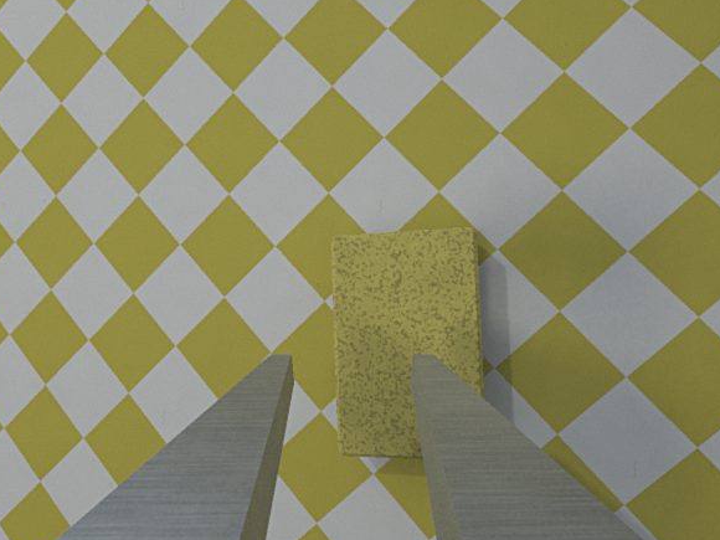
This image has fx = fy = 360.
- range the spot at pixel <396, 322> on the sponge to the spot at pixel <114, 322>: 17.7 cm.
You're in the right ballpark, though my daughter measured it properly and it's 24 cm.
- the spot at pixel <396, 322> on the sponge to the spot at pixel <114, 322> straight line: 24 cm.
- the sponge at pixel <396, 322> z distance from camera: 22.6 cm.
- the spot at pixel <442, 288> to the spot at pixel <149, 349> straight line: 24 cm.
